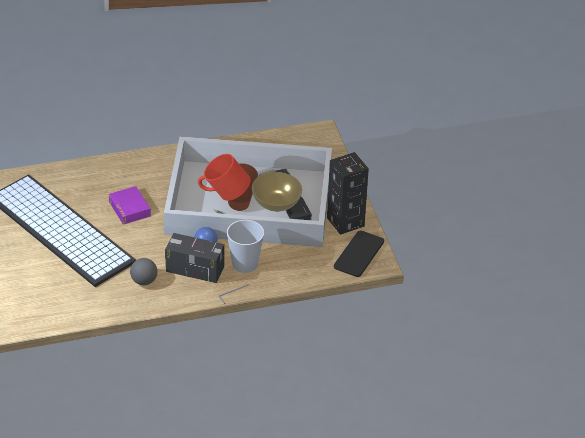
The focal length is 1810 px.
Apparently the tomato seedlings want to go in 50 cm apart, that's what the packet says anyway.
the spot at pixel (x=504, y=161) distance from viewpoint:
573 cm
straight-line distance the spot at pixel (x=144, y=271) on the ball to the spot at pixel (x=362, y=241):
57 cm
